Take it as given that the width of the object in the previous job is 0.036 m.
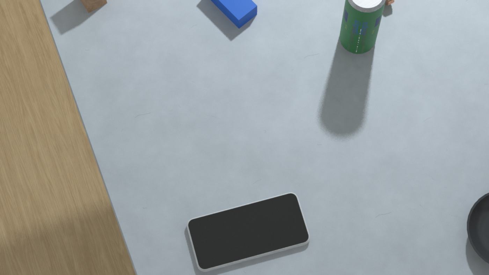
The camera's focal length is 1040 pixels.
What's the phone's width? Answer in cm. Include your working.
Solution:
Distance ~ 139.4 cm
Edges: (241, 205), (255, 258)
Apparent span = sqrt((255 - 241)**2 + (258 - 205)**2) = 55 px
Physical span = distance * apparent span / focal length = 139.4 * 55 / 1040 = 7.4 cm
